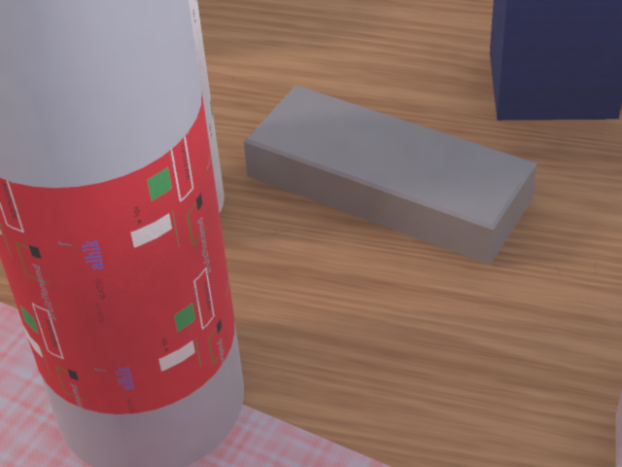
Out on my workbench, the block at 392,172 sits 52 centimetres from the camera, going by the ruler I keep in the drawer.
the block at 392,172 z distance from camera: 52 centimetres.
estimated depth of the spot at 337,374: 47.2 centimetres.
